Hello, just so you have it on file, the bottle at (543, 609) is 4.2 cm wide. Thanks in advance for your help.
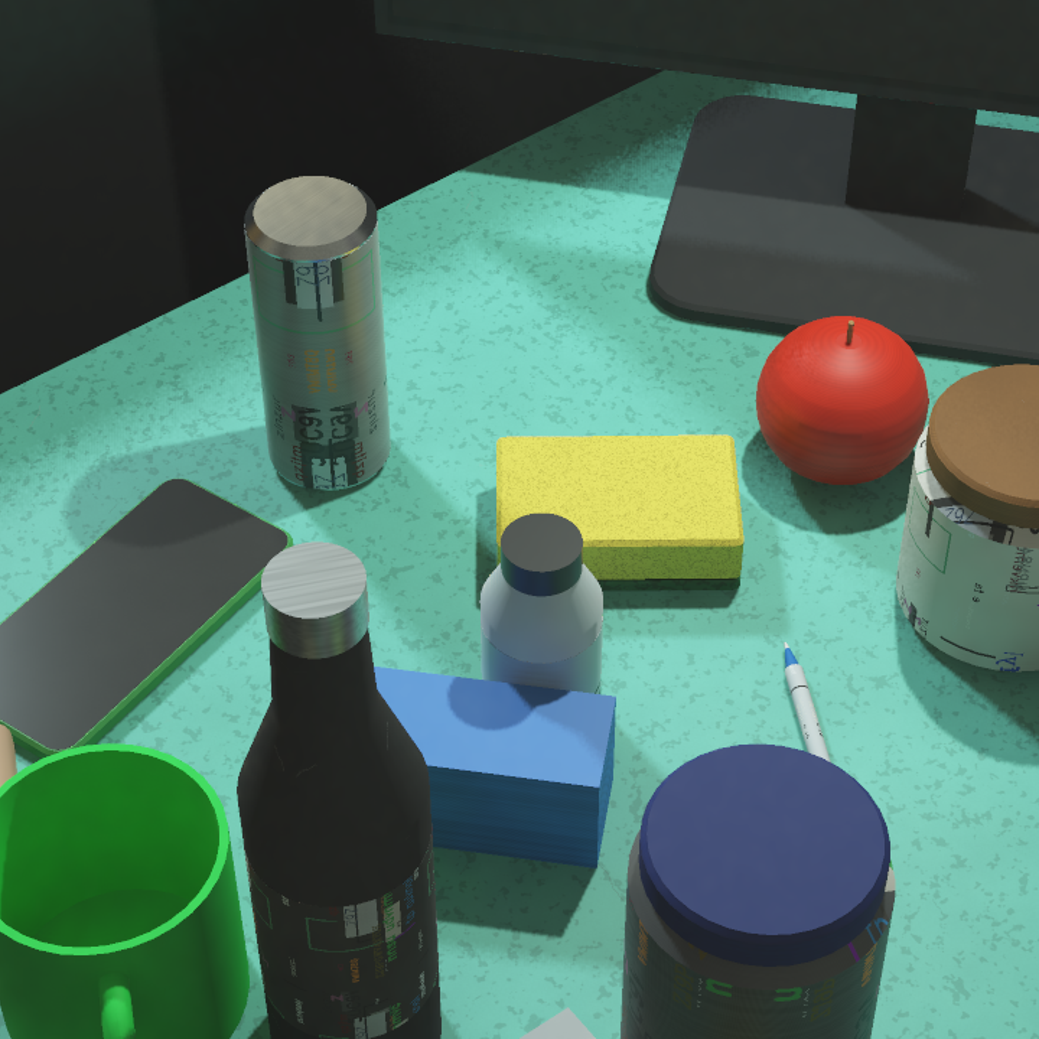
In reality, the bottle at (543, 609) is 4.2 cm wide.
